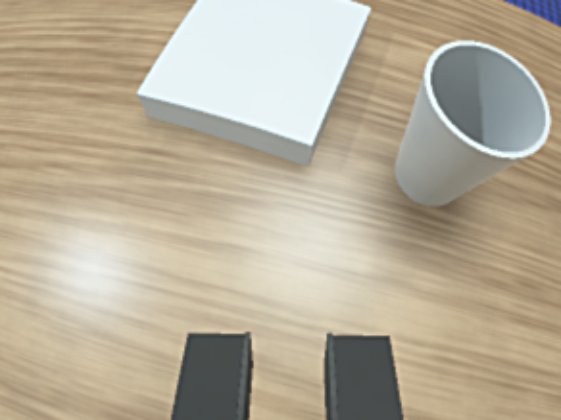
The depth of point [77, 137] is 34 centimeters.
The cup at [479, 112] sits 28 centimeters from the camera.
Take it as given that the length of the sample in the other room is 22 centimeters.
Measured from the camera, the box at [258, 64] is 32 centimeters away.
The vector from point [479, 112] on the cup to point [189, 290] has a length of 24 centimeters.
